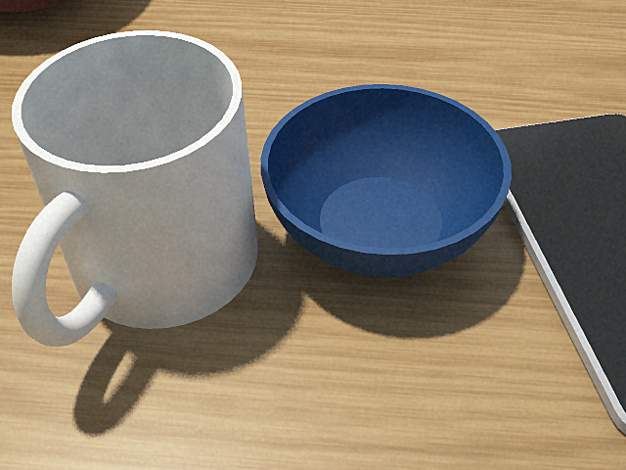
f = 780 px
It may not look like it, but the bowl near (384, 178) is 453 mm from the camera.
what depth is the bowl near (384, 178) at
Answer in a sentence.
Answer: The z-distance from the camera to the bowl near (384, 178) is 453 mm.
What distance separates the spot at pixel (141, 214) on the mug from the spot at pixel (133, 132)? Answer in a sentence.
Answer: The direct distance between the spot at pixel (141, 214) on the mug and the spot at pixel (133, 132) works out to 102 mm.
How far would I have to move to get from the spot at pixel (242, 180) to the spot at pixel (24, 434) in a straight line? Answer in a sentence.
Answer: The segment joining the spot at pixel (242, 180) and the spot at pixel (24, 434) has a length of 151 mm.
